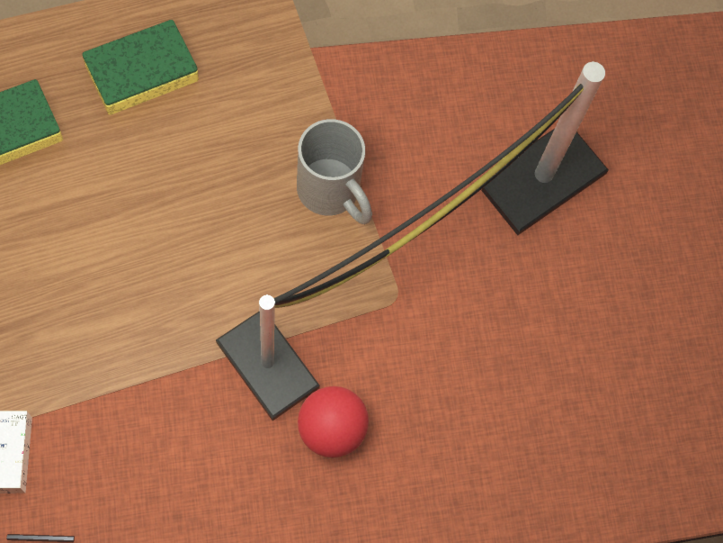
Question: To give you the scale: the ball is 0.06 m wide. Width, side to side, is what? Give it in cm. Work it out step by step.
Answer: Physical size ≈ 6.0 cm (from the question)
No estimate is needed, so the answer is 6.0 cm.
